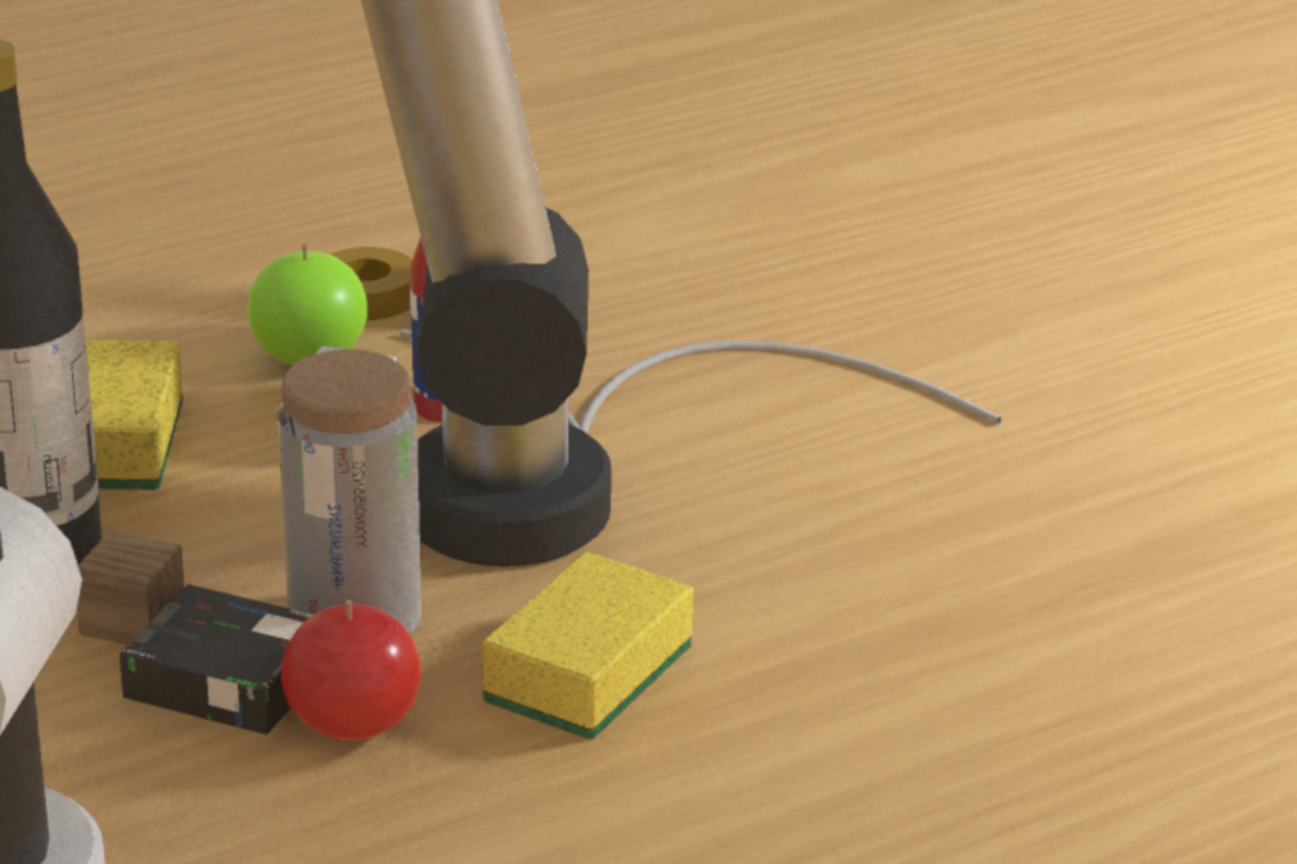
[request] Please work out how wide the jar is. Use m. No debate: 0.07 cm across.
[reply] That 0.07 cm doesn't fit this picture. I'd estimate 0.07 meters.
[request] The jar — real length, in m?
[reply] ~0.13 meters
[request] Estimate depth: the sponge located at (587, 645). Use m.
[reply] ~1.61 meters
